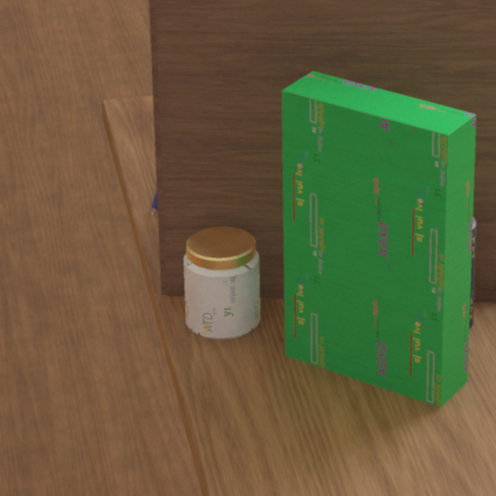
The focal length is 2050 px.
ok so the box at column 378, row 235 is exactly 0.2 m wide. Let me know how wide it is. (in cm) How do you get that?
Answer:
Actual size = 20.0 cm, as given
Answer: 20.0 cm
